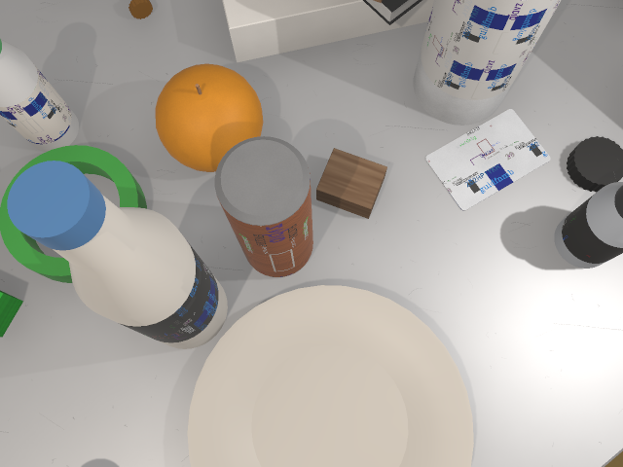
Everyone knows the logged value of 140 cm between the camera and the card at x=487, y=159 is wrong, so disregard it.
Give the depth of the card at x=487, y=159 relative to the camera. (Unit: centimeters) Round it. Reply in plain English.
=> 46 cm from the camera.
